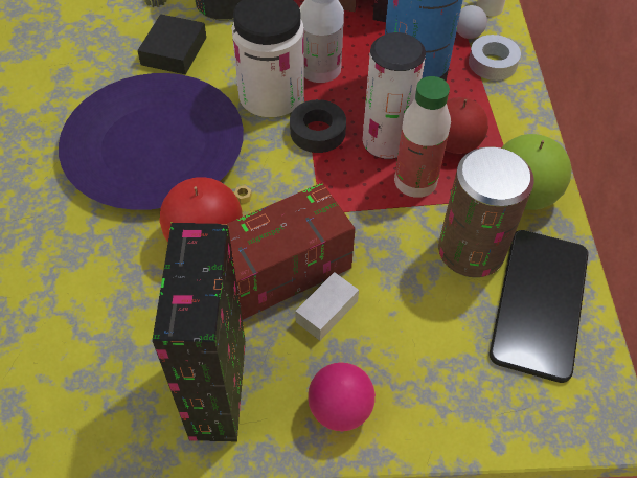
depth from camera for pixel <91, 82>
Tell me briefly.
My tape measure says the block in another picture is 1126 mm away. The depth is 876 mm.
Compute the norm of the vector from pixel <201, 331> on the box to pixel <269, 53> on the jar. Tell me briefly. Just about 373 mm.
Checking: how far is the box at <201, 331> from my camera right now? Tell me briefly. The depth is 484 mm.
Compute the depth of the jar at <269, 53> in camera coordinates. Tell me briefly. I'd estimate 763 mm.
